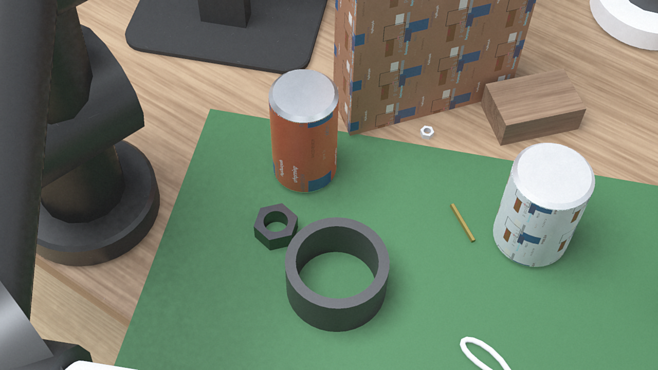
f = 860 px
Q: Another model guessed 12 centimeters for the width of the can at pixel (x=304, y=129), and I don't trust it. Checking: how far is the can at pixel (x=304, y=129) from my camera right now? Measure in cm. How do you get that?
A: True size ≈ 6.4 cm
Edges: (270, 131), (337, 131)
Apparent size = 337 − 270 = 67 px
Distance = focal length × true size ÷ apparent size = 860 × 6.4 ÷ 67 = 82.1 cm
